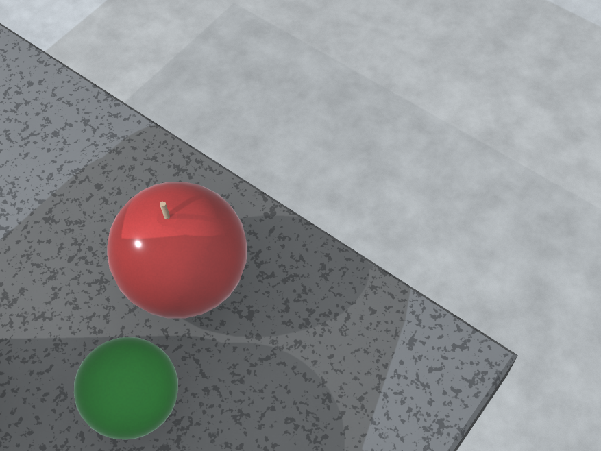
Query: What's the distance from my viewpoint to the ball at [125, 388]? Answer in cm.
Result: Estimated at 32.6 cm.
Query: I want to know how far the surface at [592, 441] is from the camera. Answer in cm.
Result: The camera is 106.5 cm from the surface at [592, 441].
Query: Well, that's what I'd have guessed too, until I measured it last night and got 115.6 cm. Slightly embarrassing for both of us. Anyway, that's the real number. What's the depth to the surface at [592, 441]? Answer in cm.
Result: No need to estimate: it's 115.6 cm.
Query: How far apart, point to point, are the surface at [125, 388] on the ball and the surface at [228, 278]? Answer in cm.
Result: I get 7 cm.
